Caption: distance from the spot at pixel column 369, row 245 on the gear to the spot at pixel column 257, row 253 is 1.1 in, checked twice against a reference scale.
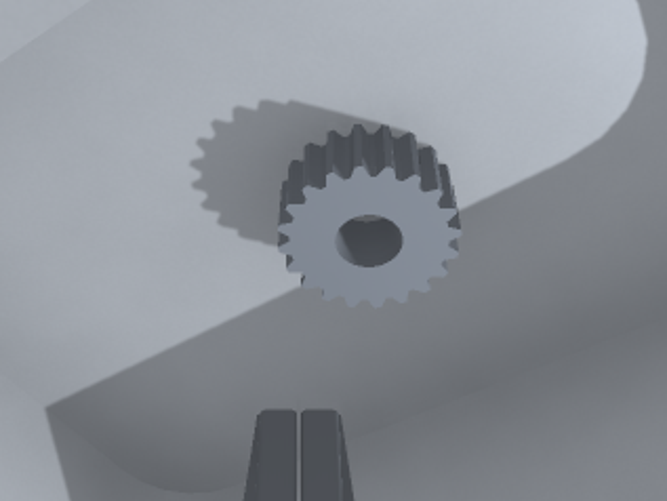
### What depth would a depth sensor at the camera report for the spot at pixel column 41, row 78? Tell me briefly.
6.5 in from the camera.

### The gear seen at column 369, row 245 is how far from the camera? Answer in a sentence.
It's 7.2 in away.

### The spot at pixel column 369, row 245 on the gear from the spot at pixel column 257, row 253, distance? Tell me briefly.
1.1 in

